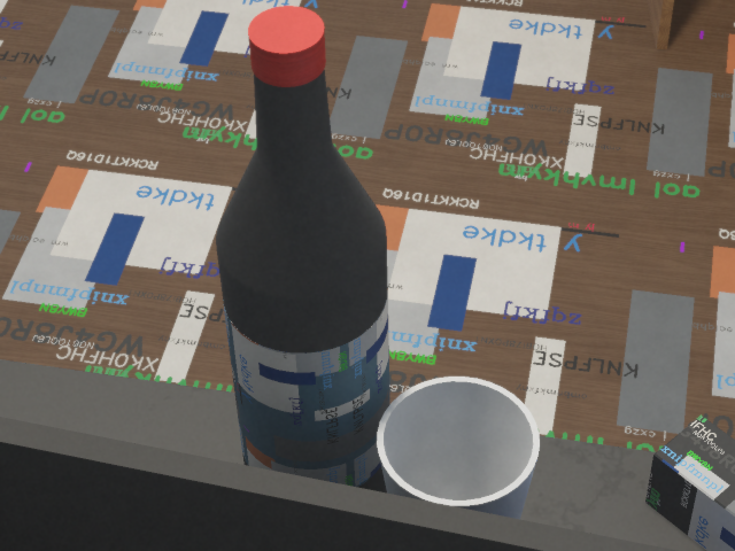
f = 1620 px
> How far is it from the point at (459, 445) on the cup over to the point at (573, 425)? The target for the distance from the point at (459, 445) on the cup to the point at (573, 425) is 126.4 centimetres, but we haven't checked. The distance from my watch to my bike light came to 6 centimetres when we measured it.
92.3 centimetres
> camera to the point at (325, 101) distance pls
65.9 centimetres
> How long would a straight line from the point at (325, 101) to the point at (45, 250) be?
129.1 centimetres
